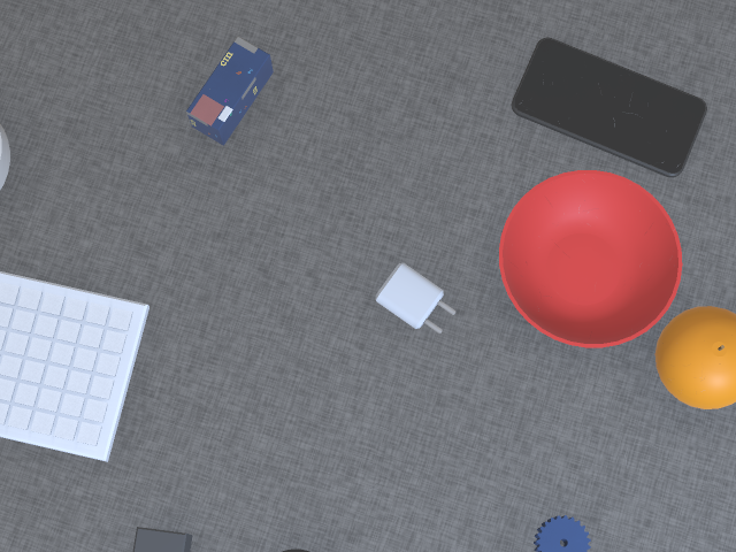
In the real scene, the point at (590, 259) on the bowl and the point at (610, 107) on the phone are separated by 13 cm, point to point.
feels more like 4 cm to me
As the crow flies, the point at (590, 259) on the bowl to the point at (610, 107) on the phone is 13 cm.
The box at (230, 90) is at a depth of 113 cm.
